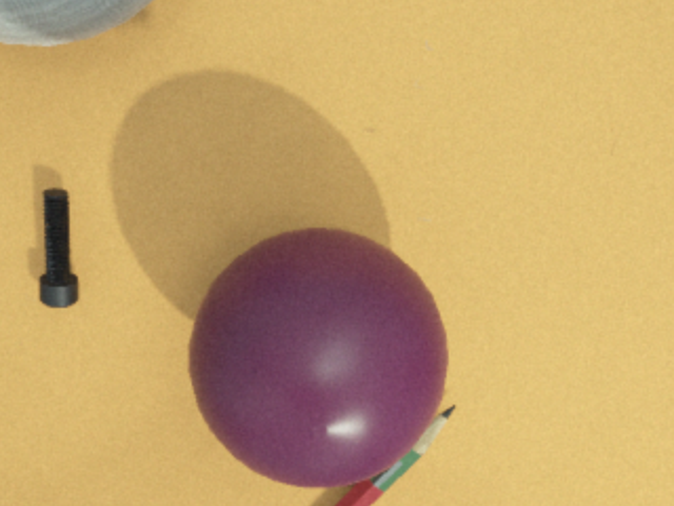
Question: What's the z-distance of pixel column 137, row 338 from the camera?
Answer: 0.216m, roughly.

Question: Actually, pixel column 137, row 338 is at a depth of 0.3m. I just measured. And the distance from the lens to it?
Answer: That's 0.3m.

